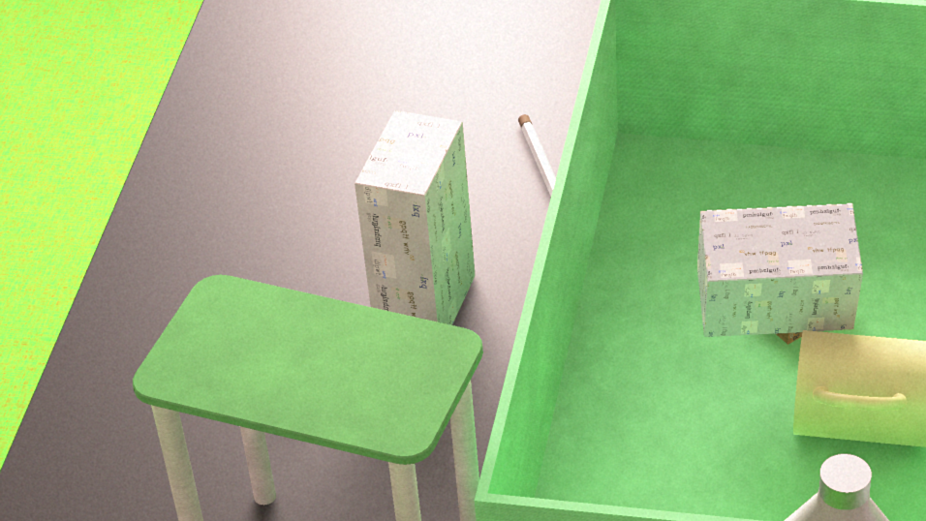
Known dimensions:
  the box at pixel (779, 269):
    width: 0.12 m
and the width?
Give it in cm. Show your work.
True size = 12.0 cm (given)
Answer: 12.0 cm
